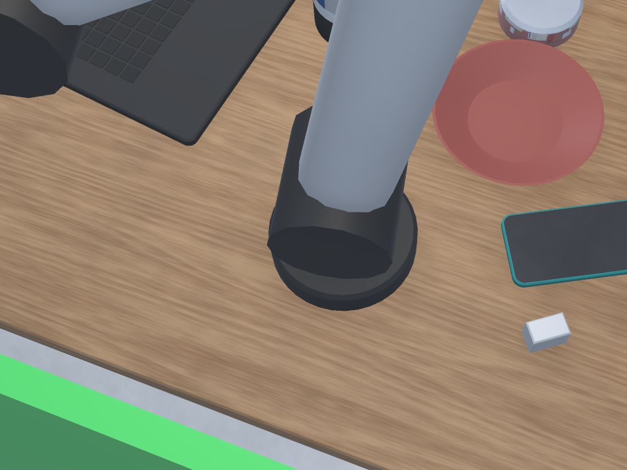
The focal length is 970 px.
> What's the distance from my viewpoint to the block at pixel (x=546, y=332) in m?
0.85 meters
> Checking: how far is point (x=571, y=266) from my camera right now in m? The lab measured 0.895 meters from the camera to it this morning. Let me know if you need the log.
0.895 meters
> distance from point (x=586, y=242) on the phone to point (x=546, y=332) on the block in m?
0.109 meters
